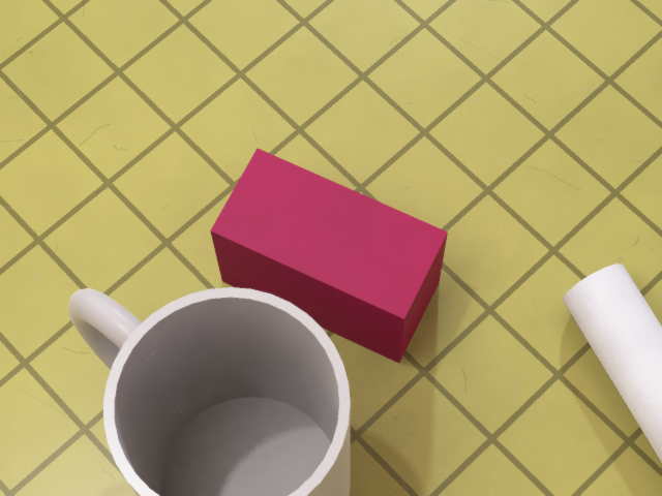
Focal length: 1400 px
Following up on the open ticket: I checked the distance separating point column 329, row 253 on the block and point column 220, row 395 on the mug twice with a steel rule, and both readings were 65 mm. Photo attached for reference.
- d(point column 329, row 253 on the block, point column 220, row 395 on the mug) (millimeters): 65
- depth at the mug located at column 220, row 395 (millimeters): 487
